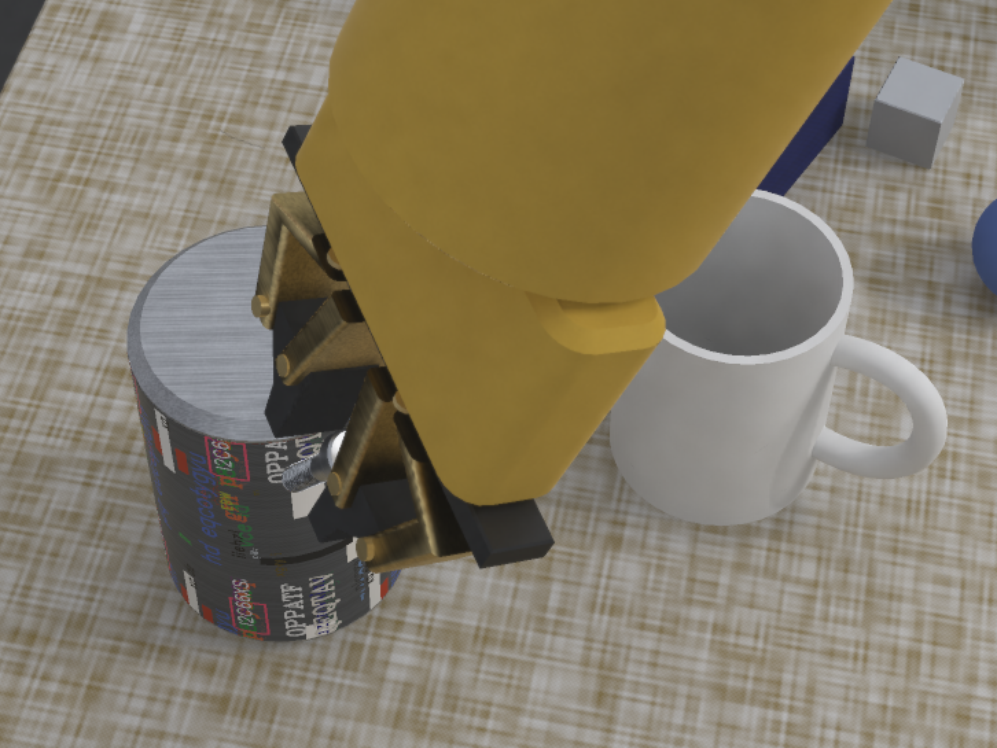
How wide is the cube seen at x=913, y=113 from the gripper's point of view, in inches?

1.1

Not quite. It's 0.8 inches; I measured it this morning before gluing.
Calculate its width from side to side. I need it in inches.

0.8

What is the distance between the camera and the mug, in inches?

18.5

